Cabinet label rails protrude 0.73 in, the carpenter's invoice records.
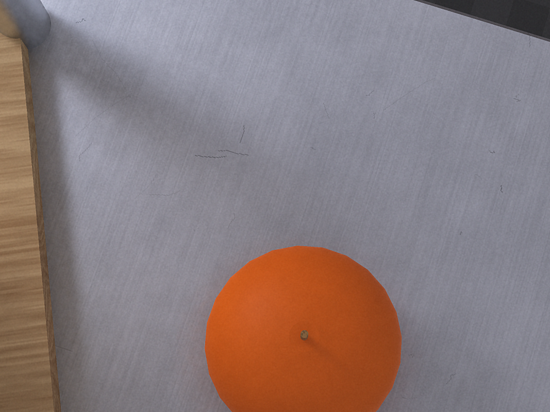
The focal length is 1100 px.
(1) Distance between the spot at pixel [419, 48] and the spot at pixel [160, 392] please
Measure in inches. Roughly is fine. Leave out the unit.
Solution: 7
